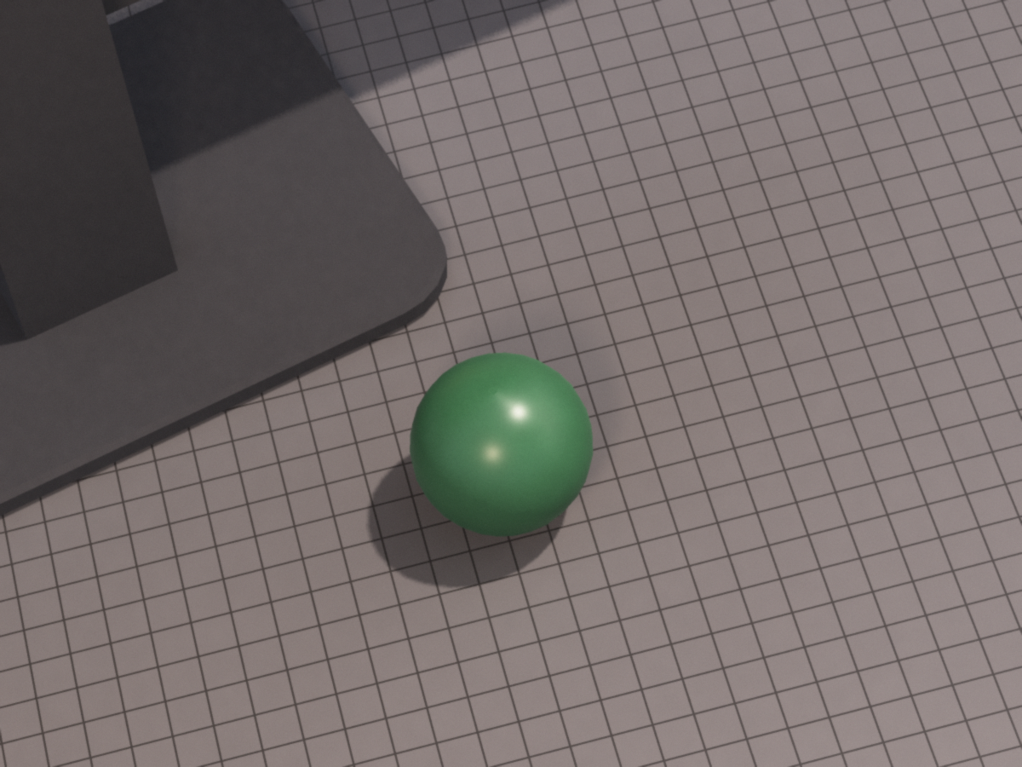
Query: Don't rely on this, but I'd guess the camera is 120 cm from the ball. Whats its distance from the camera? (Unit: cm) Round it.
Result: 99 cm
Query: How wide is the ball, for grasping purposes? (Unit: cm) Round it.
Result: 6 cm
